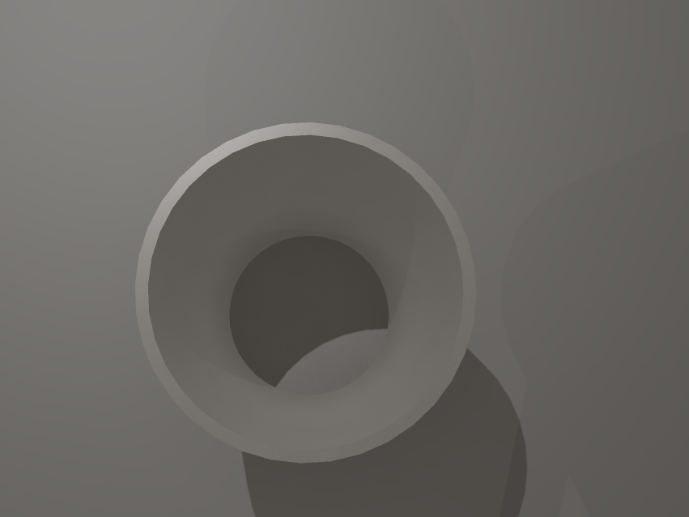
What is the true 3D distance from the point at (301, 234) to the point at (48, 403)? 94mm.
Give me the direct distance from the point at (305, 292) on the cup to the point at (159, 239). 102mm.
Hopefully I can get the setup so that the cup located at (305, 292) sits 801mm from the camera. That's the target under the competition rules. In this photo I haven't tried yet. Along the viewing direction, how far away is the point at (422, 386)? 295mm.
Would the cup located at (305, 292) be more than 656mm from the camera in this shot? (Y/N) N.
